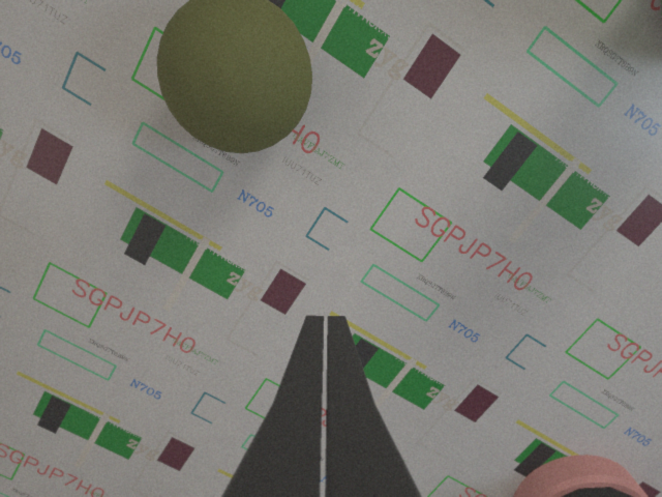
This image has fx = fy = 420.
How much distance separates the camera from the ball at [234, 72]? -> 15.7 cm.
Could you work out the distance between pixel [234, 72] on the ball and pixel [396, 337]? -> 18.1 cm.
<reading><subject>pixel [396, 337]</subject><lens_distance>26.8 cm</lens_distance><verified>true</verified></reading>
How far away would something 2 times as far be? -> 53.6 cm.
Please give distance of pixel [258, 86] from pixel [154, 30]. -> 9.3 cm.
